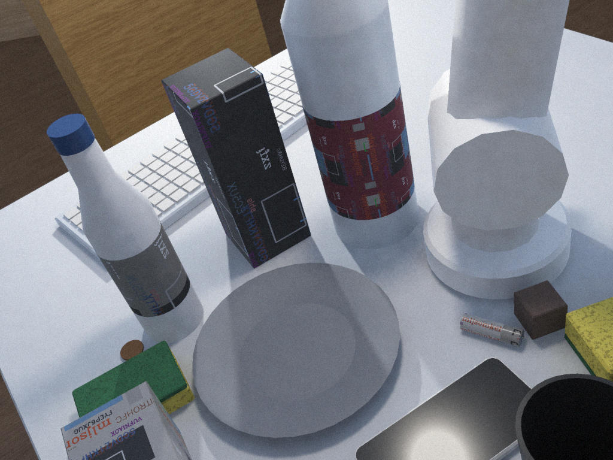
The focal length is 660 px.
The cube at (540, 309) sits 21 inches from the camera.
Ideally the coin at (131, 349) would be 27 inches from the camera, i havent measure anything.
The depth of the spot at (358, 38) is 20 inches.
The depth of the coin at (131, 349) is 25 inches.
